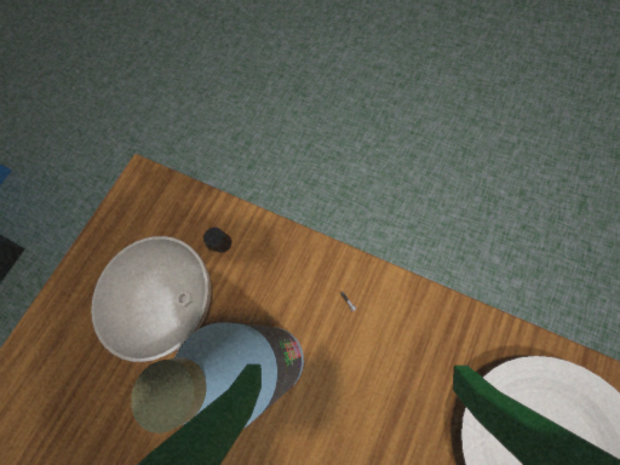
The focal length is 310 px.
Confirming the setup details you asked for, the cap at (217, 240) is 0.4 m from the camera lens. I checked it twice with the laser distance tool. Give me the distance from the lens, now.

0.4 m

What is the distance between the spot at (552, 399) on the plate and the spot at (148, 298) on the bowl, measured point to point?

0.481 m

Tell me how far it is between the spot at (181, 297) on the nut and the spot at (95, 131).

1.995 m

